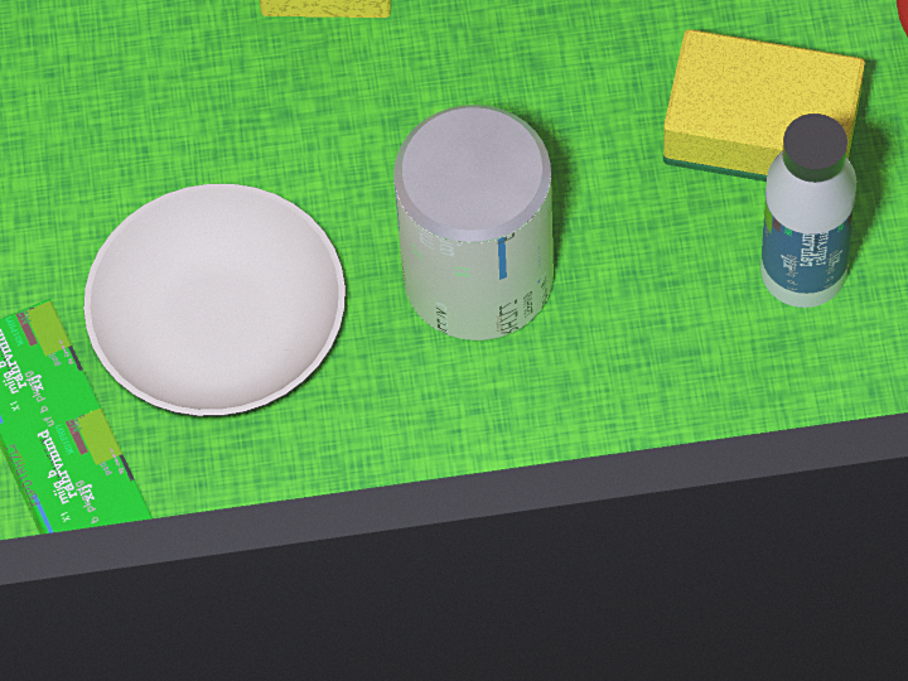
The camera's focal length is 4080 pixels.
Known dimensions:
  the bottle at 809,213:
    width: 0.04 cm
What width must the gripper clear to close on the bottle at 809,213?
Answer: Roughly 0.04 m. The 0.04 cm figure must have the wrong number or unit.
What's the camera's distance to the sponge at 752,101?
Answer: 2.02 m.
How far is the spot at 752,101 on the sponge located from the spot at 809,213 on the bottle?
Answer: Roughly 0.11 m in a straight line.
